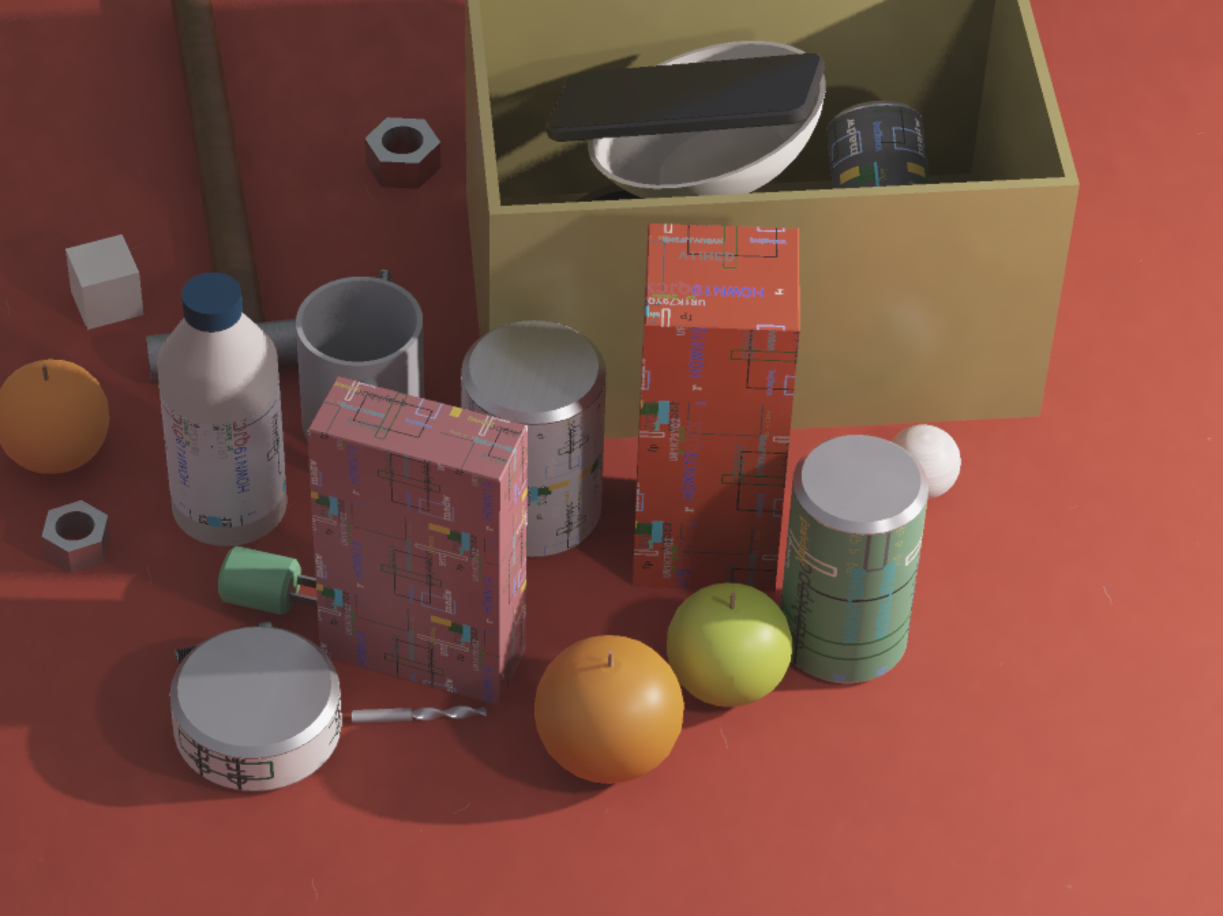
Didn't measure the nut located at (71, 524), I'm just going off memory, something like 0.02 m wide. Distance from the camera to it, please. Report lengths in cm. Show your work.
Physical size ≈ 3.6 cm
Edge pixels: (43, 547), (108, 525)
Size in the image = sqrt((108 - 43)^2 + (547 - 525)^2) = 69 px
Focal length ≈ 3410 px
Distance = focal length * physical size / size in the image = 3410 * 3.6 / 69 = 177.9 cm
